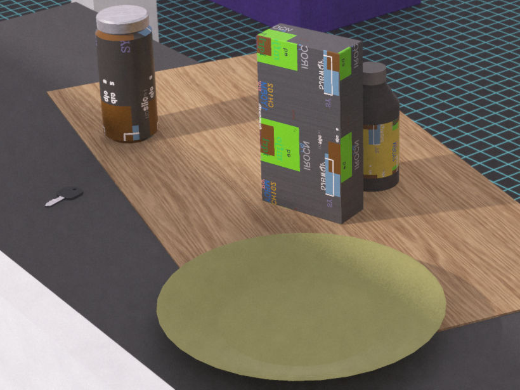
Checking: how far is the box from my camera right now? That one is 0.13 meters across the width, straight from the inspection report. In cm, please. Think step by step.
Physical span ≈ 13.0 cm (as stated)
Opposite edges: (259, 124), (363, 123)
Span in the image = sqrt((363 - 259)^2 + (124 - 123)^2) = 104 px
Focal length ≈ 1540 px
Distance from the camera = focal length * physical span / span in the image = 1540 * 13.0 / 104 = 192.5 cm
